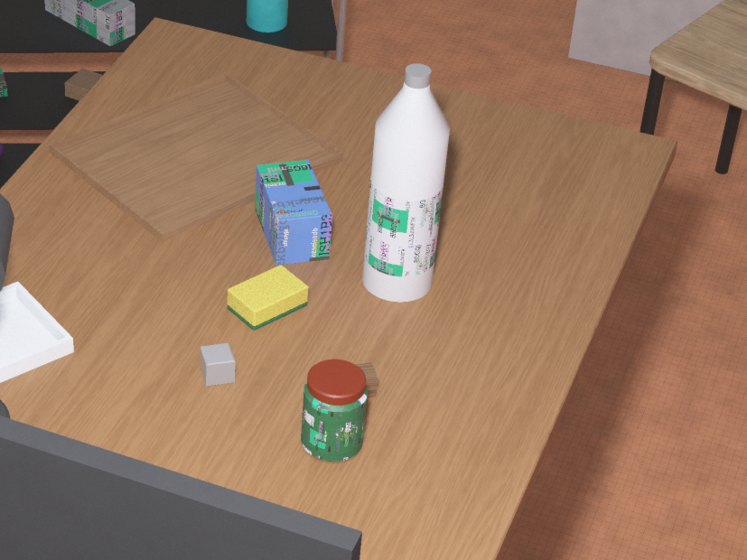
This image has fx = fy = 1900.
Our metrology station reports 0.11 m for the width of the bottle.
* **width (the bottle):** 0.11 m
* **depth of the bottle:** 2.9 m
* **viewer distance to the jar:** 2.68 m
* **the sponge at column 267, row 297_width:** 0.08 m
